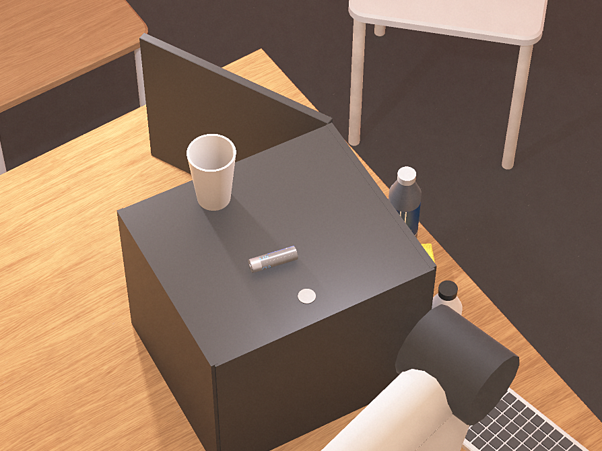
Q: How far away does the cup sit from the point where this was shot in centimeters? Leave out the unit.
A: 252
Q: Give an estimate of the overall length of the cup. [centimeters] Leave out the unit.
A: 11
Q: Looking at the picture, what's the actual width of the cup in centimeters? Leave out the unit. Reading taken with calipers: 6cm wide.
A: 6
